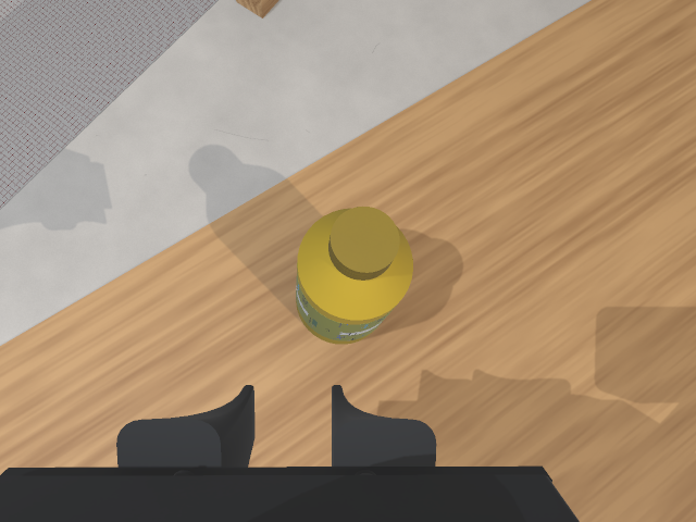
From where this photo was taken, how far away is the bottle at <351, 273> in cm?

Approx. 24.3 cm.

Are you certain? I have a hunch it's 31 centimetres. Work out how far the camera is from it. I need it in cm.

Approx. 24.3 cm.

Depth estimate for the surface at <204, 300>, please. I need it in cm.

Approx. 34.8 cm.

